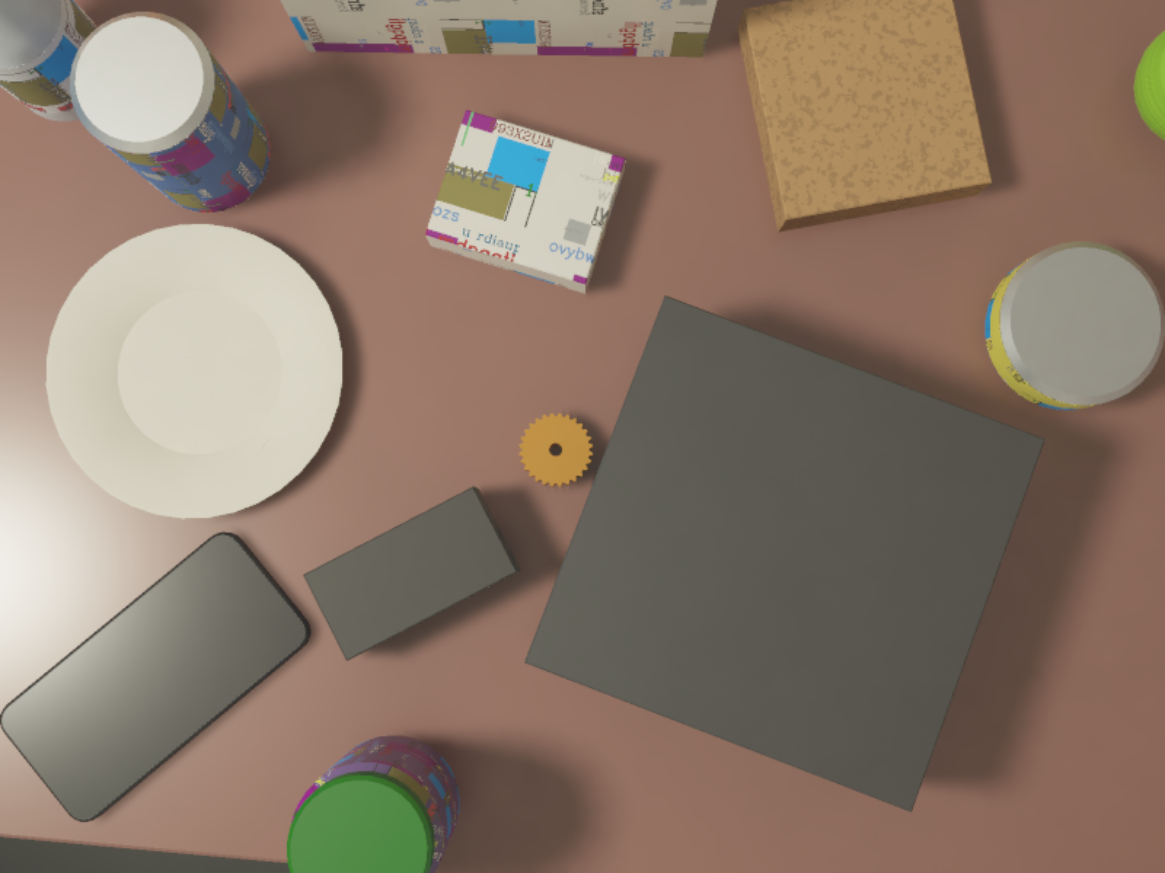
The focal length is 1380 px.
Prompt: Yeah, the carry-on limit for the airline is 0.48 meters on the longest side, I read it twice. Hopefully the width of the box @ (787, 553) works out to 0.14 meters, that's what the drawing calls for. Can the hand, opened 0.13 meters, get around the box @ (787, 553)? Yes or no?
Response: no

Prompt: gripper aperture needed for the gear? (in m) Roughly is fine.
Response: 0.03 meters

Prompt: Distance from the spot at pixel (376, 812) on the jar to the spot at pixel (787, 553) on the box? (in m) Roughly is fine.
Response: 0.22 meters

